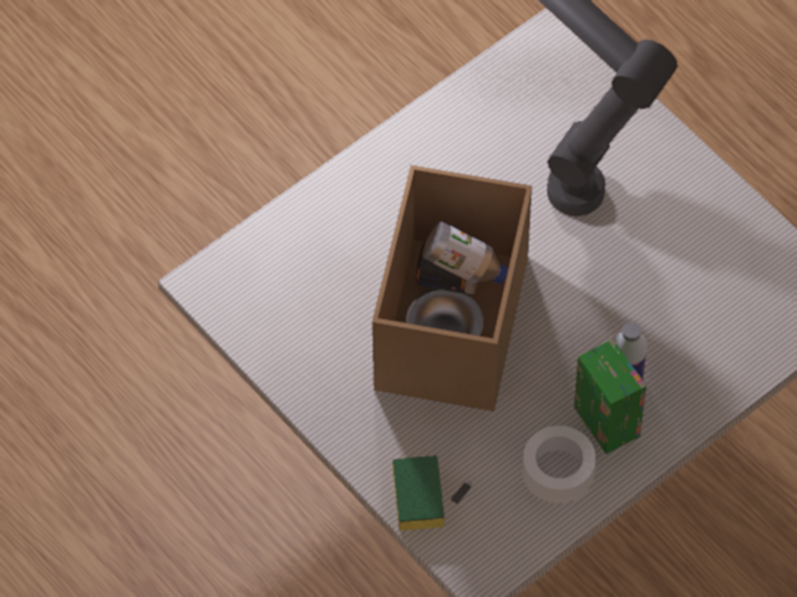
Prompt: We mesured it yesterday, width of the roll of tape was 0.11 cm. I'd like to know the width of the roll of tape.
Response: It looks closer to 0.11 metres, so I'd double-check that 0.11 cm.

